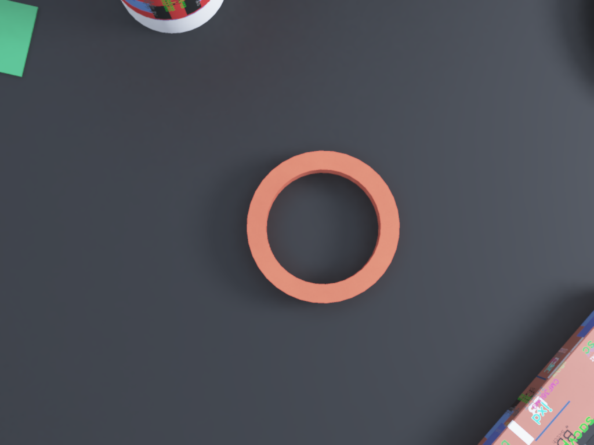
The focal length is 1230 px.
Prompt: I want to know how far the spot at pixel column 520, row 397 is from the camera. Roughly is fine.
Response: About 82 centimeters

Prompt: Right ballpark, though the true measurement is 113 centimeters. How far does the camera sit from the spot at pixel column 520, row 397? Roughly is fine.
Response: 113 centimeters

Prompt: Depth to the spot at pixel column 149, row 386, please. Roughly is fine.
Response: About 114 centimeters

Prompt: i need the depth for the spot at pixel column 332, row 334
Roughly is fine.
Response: About 114 centimeters

